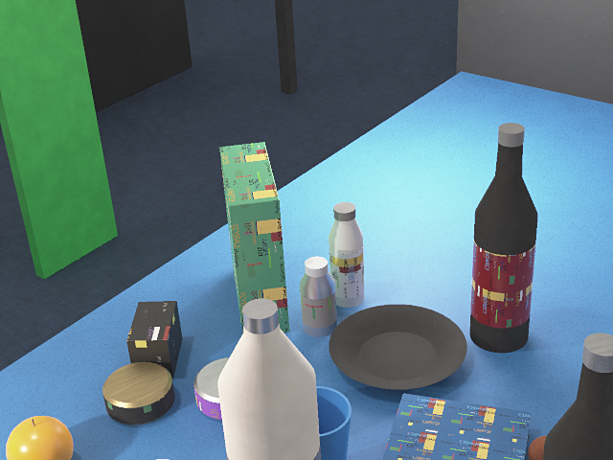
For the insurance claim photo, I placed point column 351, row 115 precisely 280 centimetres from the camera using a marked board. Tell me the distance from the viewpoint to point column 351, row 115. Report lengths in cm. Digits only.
280

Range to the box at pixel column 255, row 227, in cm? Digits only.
89

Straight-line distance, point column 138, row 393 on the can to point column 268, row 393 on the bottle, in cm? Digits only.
27.8

